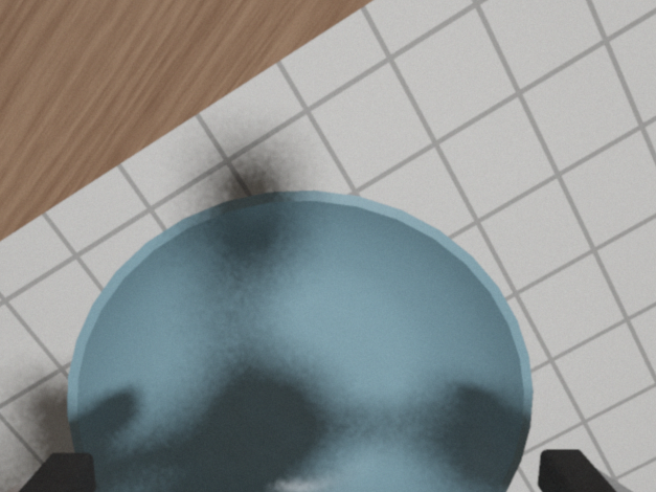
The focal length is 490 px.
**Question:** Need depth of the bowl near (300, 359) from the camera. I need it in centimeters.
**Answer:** 18

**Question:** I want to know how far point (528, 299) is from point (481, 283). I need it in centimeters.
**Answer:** 4.7

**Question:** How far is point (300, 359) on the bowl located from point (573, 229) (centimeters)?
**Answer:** 11

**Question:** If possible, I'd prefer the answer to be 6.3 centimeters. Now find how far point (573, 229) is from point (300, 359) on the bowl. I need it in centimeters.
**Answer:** 11

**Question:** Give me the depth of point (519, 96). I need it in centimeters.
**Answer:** 16.4

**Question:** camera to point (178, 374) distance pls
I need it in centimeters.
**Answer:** 17.6

